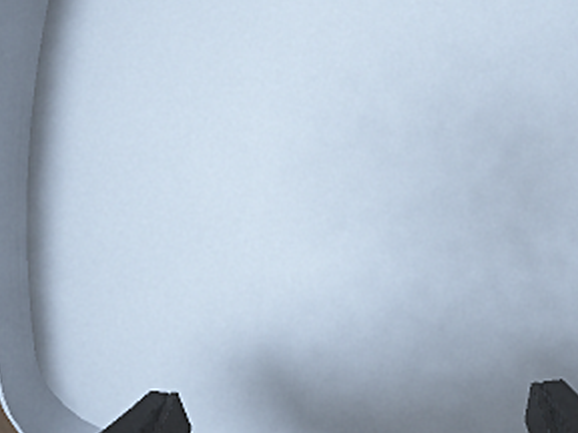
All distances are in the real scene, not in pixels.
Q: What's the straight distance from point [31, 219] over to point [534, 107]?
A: around 13.8 centimetres
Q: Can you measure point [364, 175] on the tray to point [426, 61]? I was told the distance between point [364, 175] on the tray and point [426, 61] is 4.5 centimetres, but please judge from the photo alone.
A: around 3 centimetres
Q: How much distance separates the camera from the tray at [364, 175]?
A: around 11.2 centimetres
